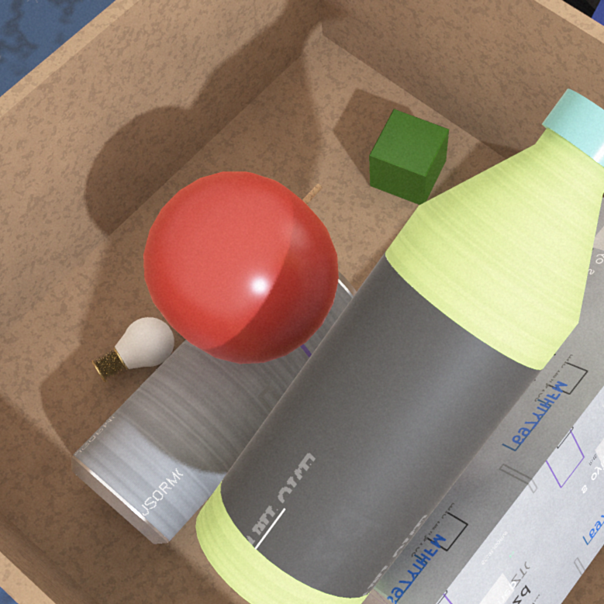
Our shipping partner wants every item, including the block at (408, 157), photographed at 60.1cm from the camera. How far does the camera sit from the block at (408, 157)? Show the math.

Actual size ≈ 3.6 cm
Edge pixels: (374, 144), (441, 169)
Apparent size = √((441 - 374)² + (169 - 144)²) = 72 px
Focal length ≈ 1000 px
Distance from the camera = focal length × actual size / apparent size = 1000 × 3.6 / 72 = 50.0 cm
